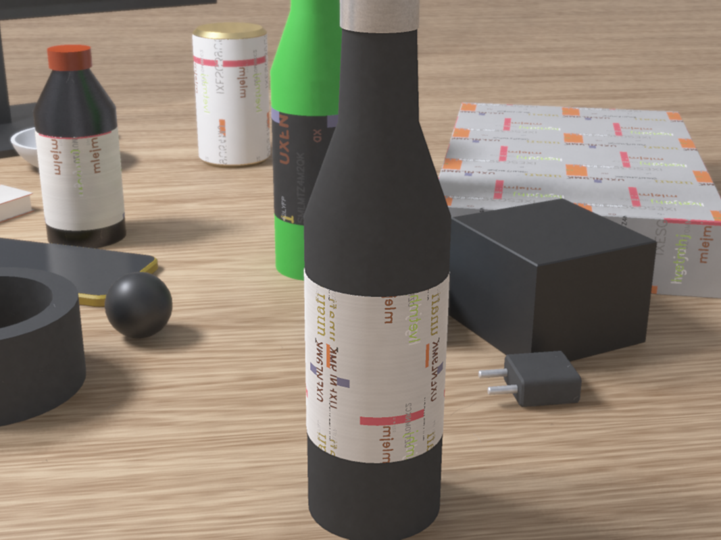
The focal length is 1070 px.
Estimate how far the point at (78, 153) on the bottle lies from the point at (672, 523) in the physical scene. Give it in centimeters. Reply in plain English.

My estimate is 47.9 cm.

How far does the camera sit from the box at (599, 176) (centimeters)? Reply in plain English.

Maybe 77.1 cm.

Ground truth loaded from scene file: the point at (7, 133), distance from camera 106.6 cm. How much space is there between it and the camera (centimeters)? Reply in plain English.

No need to estimate: it's 106.6 cm.

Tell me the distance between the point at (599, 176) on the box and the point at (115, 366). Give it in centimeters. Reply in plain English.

Straight line: 38.2 cm.

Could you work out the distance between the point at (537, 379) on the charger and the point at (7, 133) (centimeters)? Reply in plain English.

It comes to 69.2 cm.

